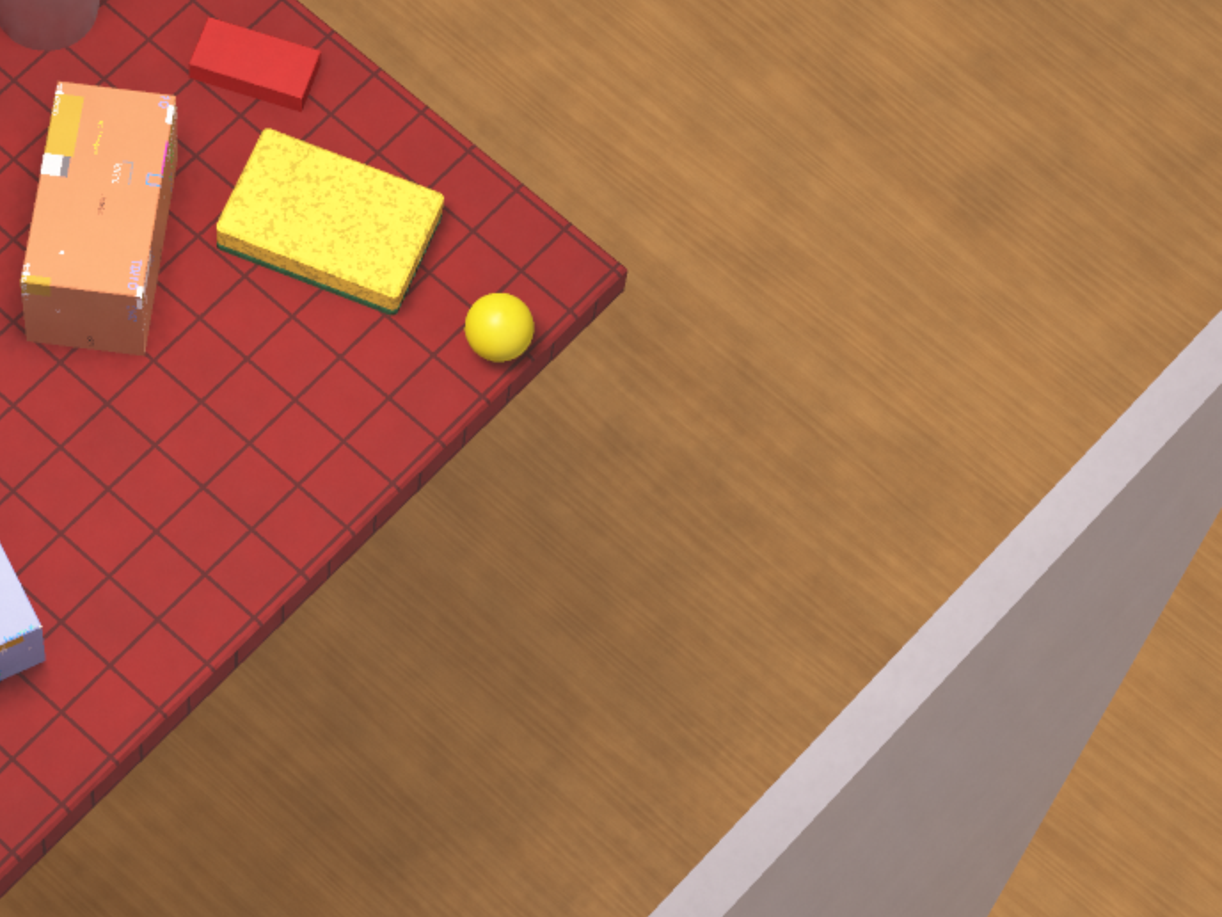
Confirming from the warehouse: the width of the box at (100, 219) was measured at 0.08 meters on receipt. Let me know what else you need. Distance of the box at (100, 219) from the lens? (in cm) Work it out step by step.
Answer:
Real span = 8.0 cm (as stated)
Opposite edges: (34, 207), (164, 229)
Span in pixels = sqrt((164 - 34)^2 + (229 - 207)^2) = 132 px
Focal length: about 3800 px
Distance = focal length * real span / span in pixels = 3800 * 8.0 / 132 = 230.3 cm
